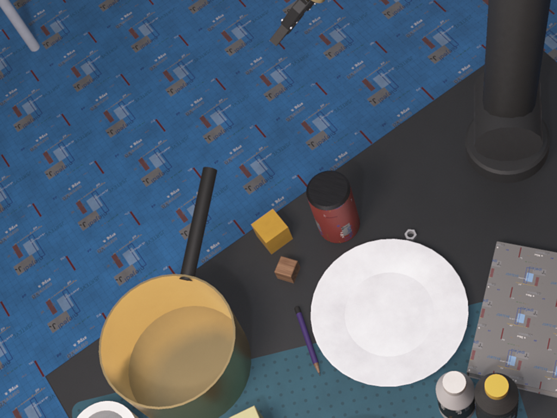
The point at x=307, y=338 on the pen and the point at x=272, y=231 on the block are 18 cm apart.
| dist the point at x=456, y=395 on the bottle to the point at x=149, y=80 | 155 cm |
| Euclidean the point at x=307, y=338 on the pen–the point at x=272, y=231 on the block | 18 cm |
